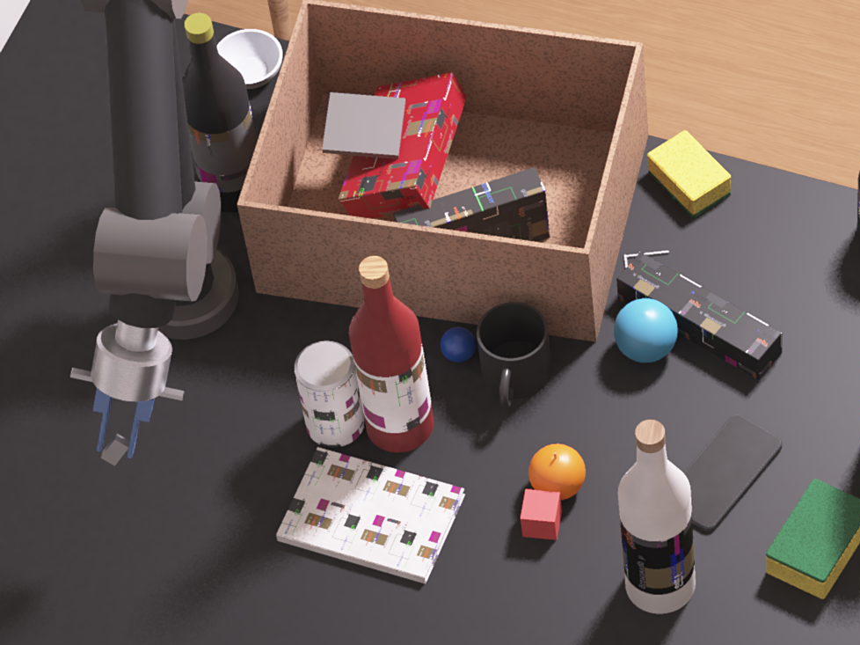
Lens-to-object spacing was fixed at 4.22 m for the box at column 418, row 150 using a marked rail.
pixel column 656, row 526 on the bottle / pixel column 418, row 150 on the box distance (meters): 0.61
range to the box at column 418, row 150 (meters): 4.22
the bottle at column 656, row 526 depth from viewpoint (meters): 3.85
